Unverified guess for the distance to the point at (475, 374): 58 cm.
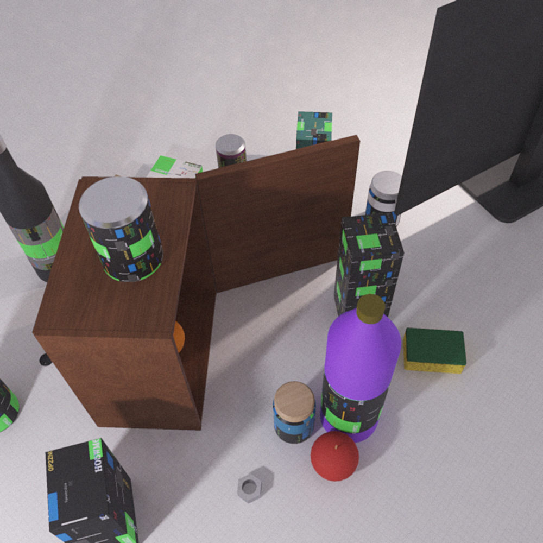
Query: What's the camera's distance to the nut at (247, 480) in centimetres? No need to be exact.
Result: Approx. 86 cm
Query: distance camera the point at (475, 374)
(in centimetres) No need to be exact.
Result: Approx. 96 cm
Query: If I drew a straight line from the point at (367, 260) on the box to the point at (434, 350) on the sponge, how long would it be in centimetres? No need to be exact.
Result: Approx. 21 cm
